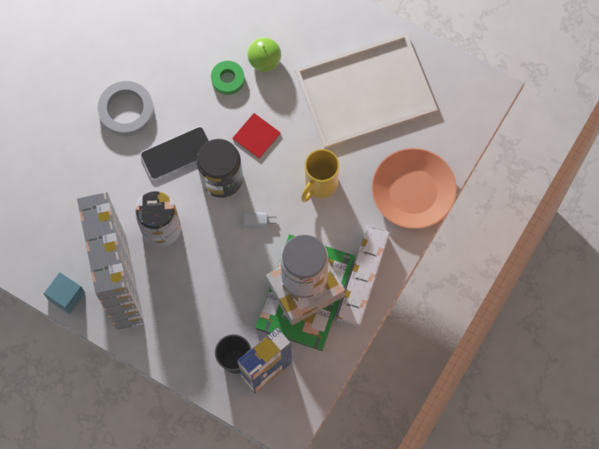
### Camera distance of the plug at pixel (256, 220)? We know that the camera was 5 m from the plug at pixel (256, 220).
5 m

